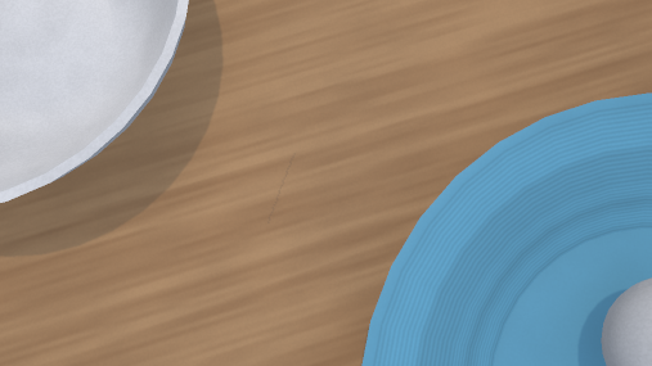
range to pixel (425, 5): 6.7 inches.
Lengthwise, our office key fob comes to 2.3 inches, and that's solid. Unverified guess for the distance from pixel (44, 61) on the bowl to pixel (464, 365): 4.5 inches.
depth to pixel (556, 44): 6.5 inches.
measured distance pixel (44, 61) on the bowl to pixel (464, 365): 7 inches.
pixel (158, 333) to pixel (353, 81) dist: 4.3 inches.
